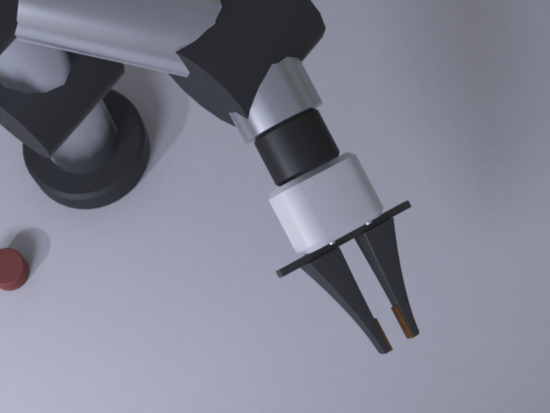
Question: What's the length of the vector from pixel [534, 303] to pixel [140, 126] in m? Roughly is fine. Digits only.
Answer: 0.4

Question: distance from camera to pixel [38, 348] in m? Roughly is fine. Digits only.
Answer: 1.08

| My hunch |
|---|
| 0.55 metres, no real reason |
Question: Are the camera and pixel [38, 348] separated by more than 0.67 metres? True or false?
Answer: true

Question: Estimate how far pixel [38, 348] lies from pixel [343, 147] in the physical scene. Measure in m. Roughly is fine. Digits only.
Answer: 0.34

